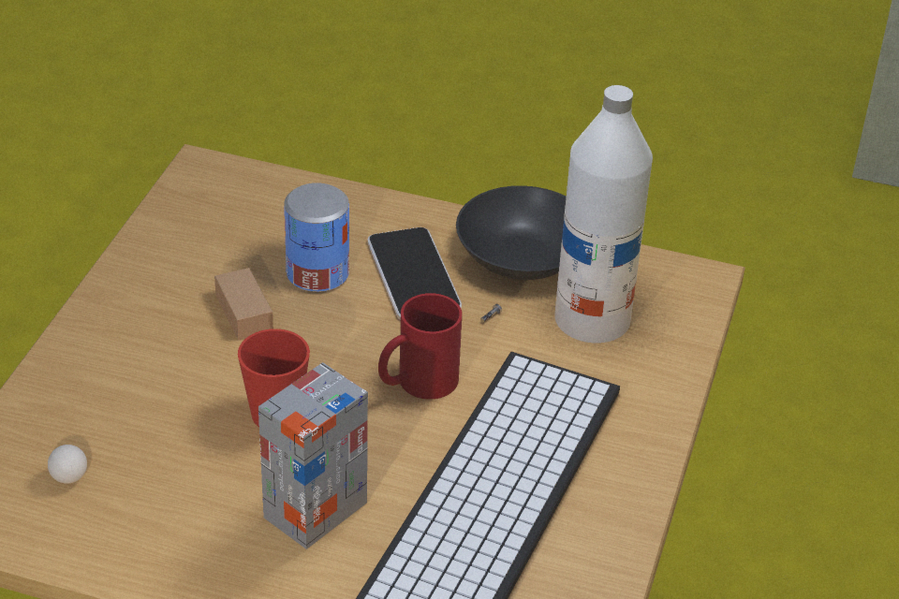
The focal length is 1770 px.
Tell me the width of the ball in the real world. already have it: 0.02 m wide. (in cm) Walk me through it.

True size = 2.0 cm (as stated)
No estimate is needed, so the answer is 2.0 cm.
